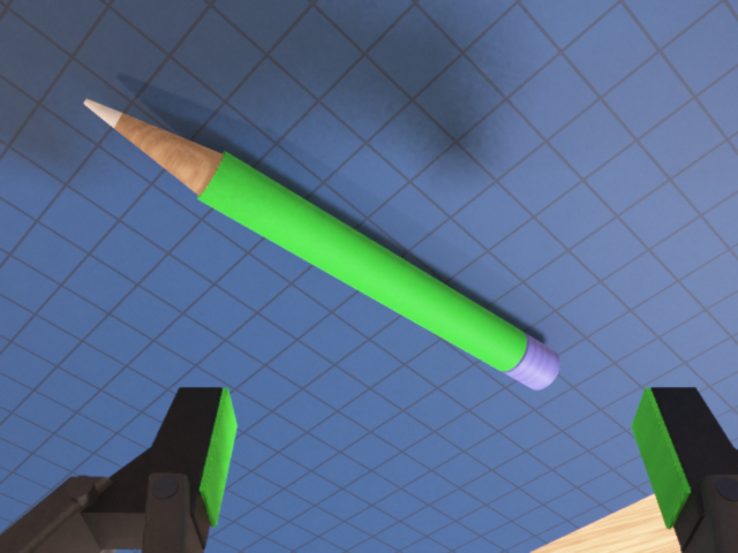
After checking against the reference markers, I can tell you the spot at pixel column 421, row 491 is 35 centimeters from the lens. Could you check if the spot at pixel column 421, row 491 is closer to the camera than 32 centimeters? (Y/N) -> N.
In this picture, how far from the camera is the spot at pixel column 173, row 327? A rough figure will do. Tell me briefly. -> Depth: 28 centimeters.
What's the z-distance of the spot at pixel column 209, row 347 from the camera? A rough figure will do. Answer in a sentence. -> It's 29 centimeters away.
